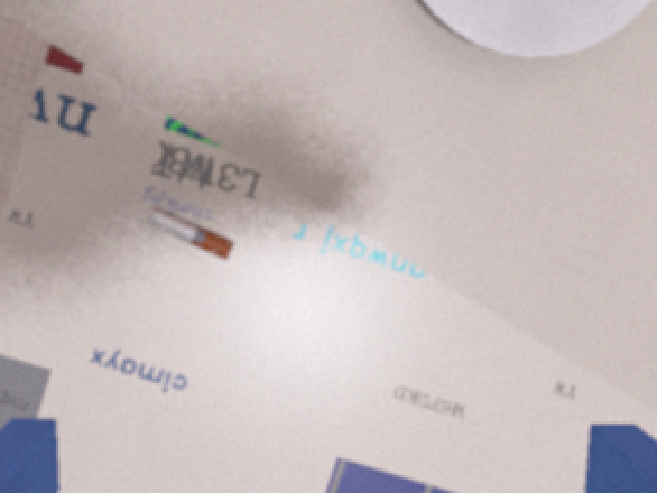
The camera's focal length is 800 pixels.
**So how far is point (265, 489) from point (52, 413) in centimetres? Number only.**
11.8

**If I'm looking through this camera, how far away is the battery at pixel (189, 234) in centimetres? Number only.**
39.2

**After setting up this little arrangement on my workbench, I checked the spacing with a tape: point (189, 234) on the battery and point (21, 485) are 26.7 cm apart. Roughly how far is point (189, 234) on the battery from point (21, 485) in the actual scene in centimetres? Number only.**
26.7

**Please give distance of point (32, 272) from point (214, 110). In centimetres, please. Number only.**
12.3

